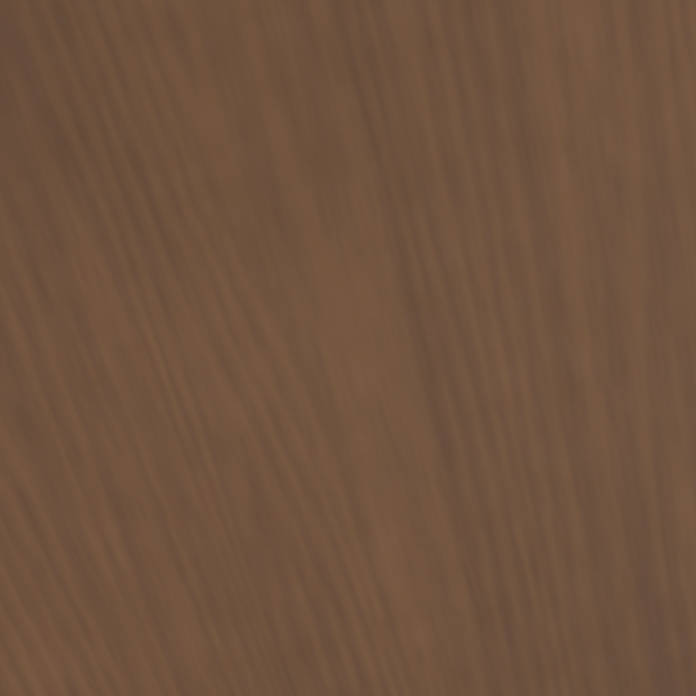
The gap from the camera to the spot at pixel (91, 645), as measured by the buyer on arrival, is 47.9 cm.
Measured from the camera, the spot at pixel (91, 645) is 47.9 cm away.
